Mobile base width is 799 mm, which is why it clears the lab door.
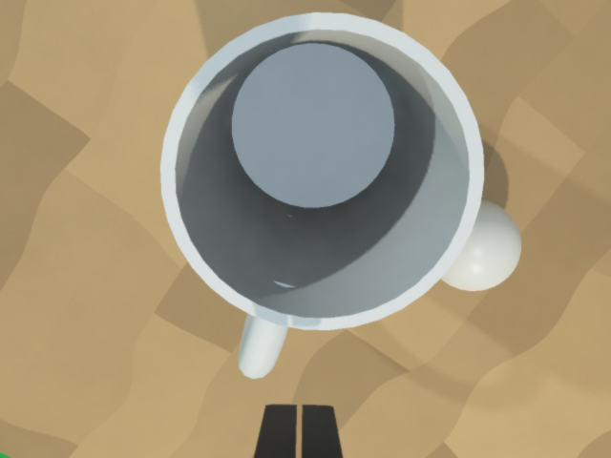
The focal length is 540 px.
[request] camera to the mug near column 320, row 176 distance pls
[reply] 209 mm
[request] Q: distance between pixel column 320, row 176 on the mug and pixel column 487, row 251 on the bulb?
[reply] 68 mm
